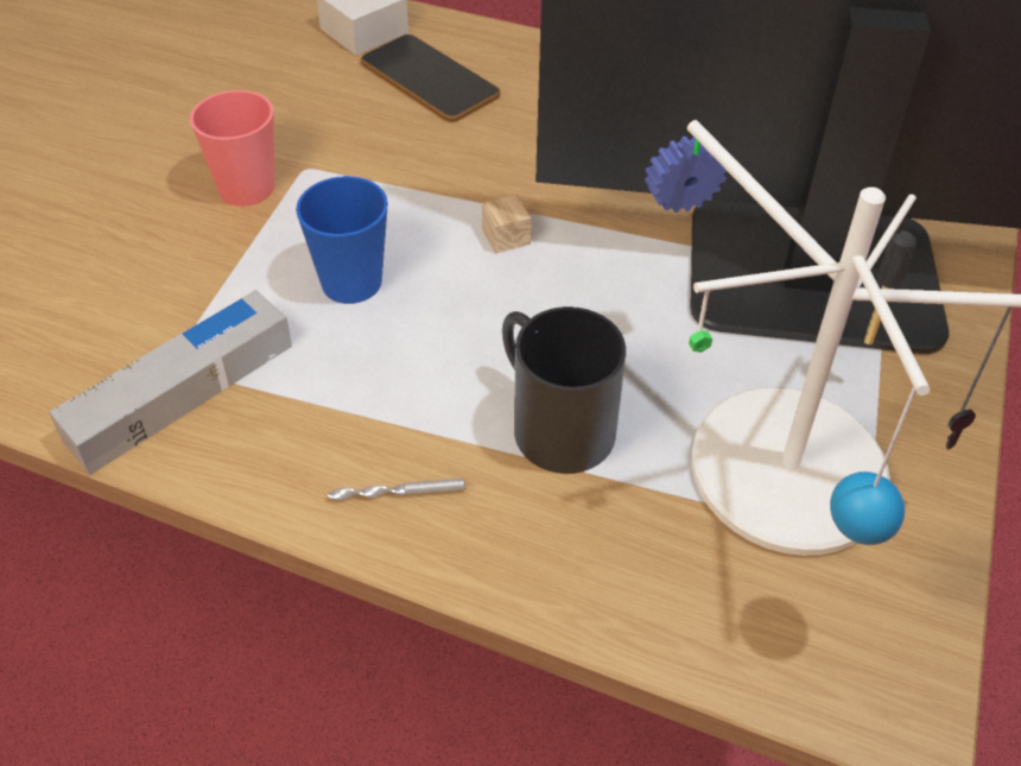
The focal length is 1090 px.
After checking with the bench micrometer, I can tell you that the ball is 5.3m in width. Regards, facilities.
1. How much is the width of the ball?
About 0.04m, going by the photo. Is 5.3m a typo?
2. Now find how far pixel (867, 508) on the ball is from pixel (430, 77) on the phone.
approximately 0.73m
